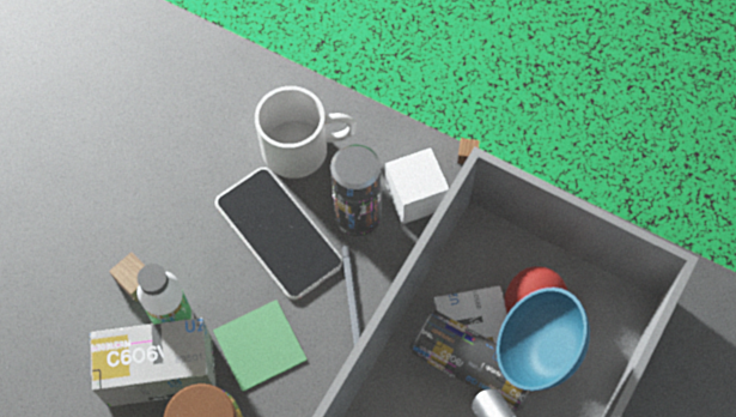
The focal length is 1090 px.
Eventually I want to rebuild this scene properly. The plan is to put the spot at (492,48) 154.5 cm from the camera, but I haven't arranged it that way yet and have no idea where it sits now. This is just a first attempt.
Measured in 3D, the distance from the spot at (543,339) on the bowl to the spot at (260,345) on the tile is 31.3 cm.
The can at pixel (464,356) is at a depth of 111.9 cm.
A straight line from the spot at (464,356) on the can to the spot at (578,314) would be 12.4 cm long.
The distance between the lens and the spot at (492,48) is 239.4 cm.
